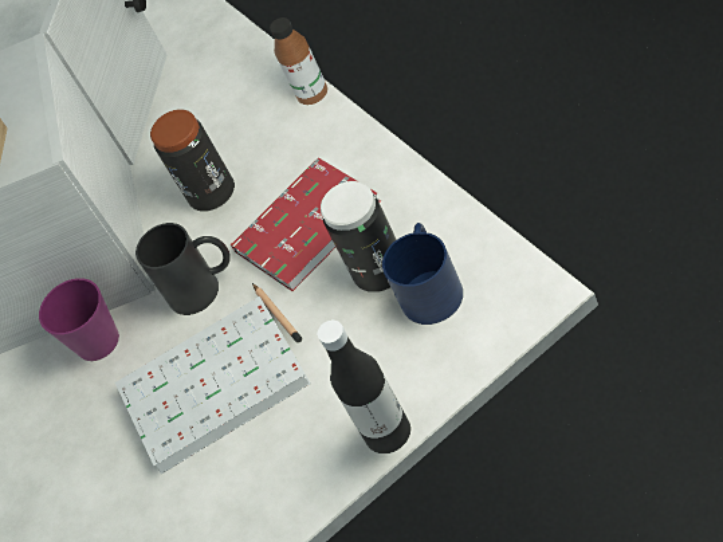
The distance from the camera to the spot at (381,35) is 12 feet.
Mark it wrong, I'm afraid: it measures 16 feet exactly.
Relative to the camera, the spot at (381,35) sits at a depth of 16 feet.
